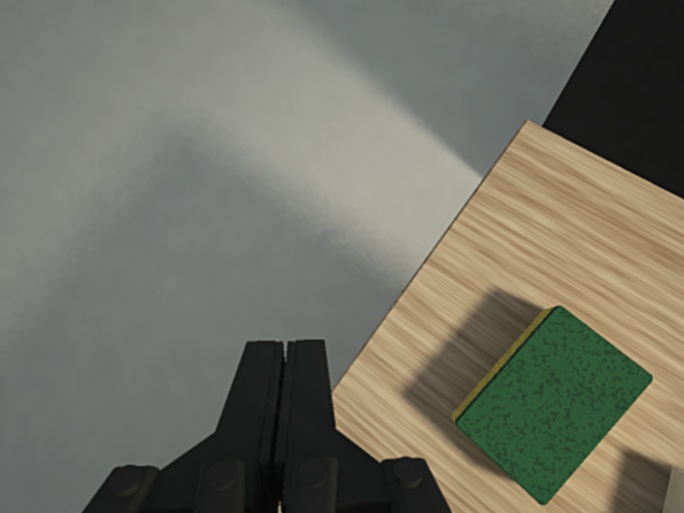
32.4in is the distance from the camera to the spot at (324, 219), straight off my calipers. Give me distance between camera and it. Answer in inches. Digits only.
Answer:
32.4
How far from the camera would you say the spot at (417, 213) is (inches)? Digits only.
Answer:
31.2
